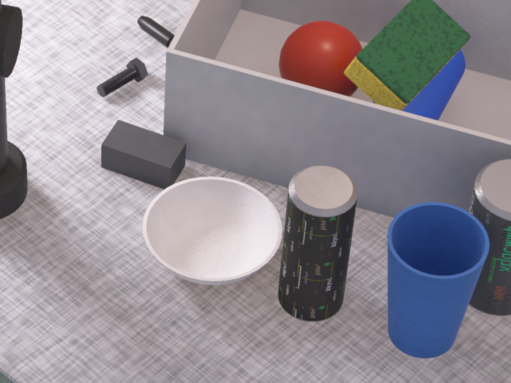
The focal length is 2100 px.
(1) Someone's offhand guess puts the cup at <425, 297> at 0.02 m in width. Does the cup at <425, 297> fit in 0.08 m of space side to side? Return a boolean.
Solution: true
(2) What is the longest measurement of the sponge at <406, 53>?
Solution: 0.1 m
